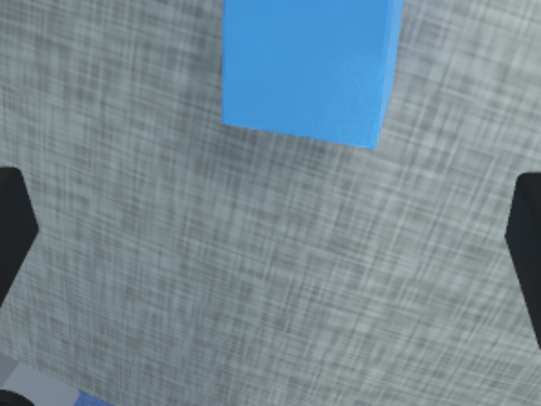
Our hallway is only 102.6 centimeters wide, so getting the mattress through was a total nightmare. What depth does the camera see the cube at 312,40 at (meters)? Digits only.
0.142
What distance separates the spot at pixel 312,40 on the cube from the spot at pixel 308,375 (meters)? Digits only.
0.166
